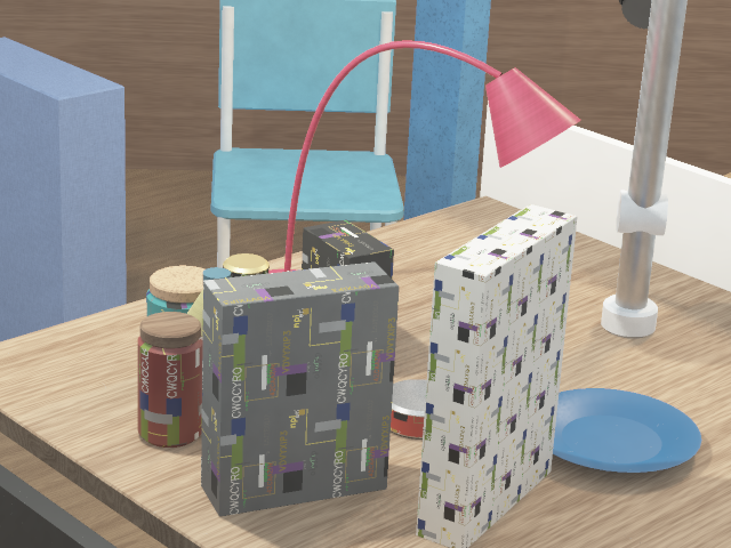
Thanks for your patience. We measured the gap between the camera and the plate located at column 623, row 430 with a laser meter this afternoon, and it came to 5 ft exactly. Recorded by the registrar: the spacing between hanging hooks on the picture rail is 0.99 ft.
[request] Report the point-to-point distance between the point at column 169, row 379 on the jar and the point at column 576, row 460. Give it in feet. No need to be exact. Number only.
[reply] 1
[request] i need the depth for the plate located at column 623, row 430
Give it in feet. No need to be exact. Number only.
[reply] 5
